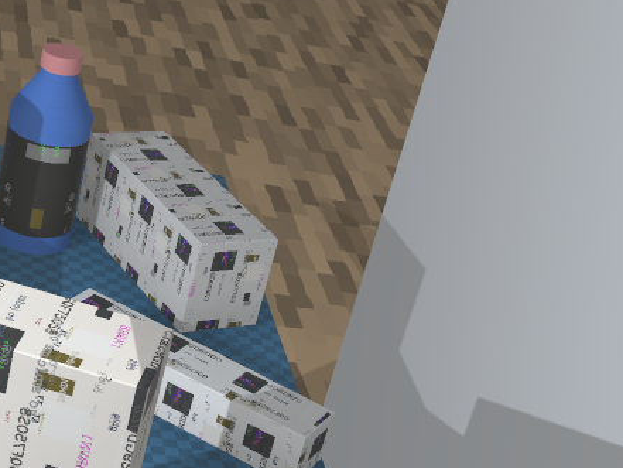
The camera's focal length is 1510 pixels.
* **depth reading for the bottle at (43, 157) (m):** 1.128
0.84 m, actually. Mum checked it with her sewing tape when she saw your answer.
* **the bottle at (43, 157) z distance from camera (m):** 0.84
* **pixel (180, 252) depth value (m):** 0.824
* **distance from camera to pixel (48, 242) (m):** 0.868
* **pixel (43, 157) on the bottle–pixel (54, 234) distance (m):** 0.05
